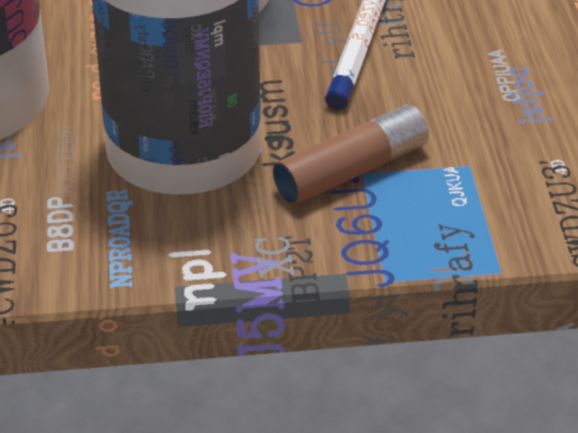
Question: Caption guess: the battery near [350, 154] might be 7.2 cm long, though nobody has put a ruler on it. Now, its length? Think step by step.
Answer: Depth ~ 67.8 cm
Opposite edges: (277, 187), (424, 119)
Size in pixels = sqrt((424 - 277)**2 + (187 - 119)**2) = 162 px
Focal length ~ 1700 px
Real size = depth * size in pixels / focal length = 67.8 * 162 / 1700 = 6.5 cm
